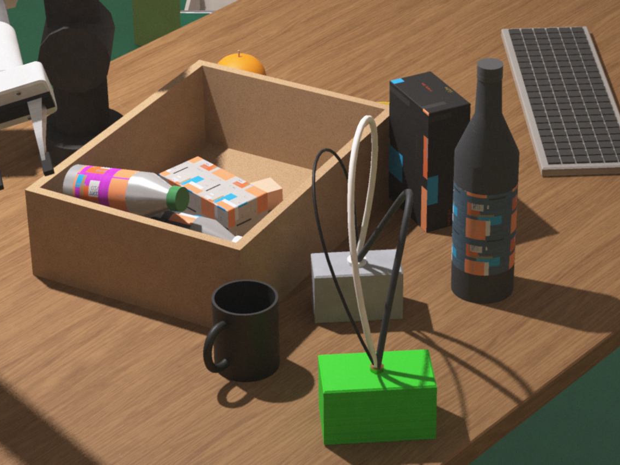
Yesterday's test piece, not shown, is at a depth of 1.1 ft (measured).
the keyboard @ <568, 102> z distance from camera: 9.5 ft
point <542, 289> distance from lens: 8.3 ft
